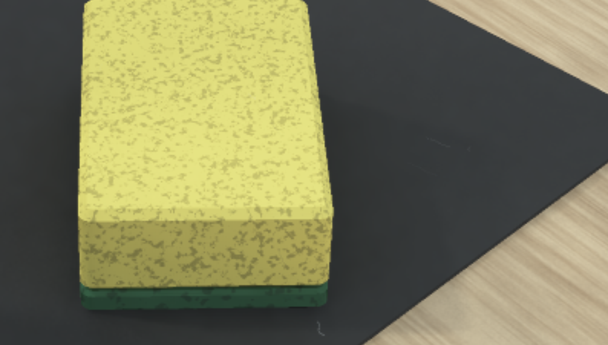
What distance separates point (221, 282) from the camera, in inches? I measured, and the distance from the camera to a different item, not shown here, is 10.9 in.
18.4 in
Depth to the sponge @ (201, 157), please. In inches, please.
18.5 in
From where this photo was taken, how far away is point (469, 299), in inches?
19 in
